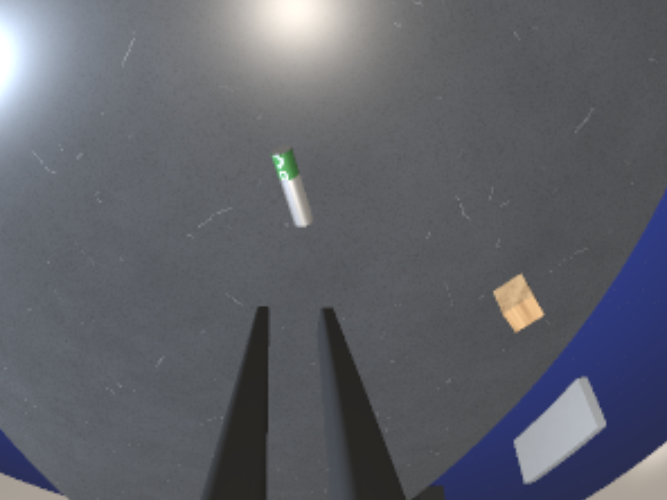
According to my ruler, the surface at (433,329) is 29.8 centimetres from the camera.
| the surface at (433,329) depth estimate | 29.8 centimetres |
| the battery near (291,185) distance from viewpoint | 20.2 centimetres |
